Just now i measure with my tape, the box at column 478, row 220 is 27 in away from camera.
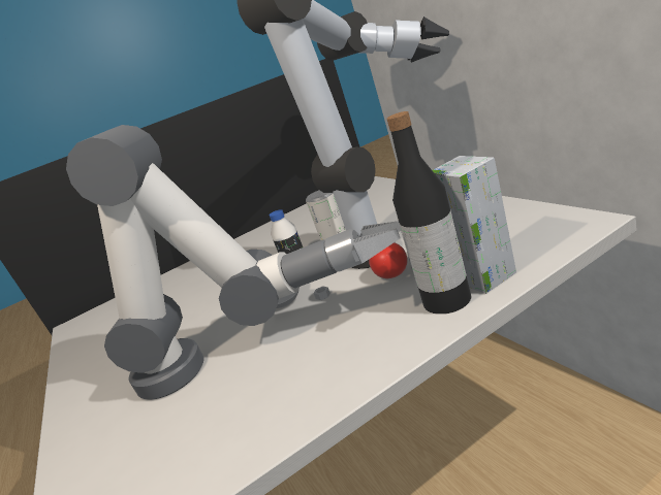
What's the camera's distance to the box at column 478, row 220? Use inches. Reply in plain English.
The distance from the camera to the box at column 478, row 220 is 27 in.
